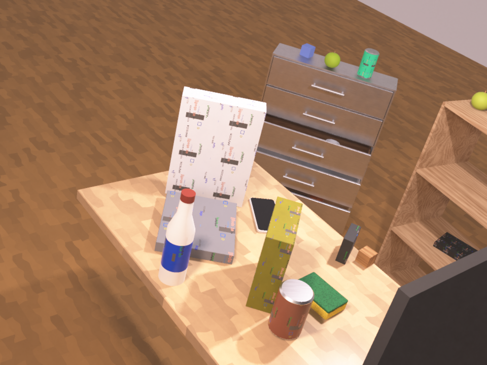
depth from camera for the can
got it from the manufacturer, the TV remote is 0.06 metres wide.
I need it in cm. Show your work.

True span ≈ 7.1 cm
Opposite edges: (274, 303), (307, 314)
Span in pixels = √((307 - 274)² + (314 - 303)²) = 35 px
Focal length ≈ 630 px
Distance from the camera = focal length · true span / span in pixels = 630 · 7.1 / 35 = 127.8 cm
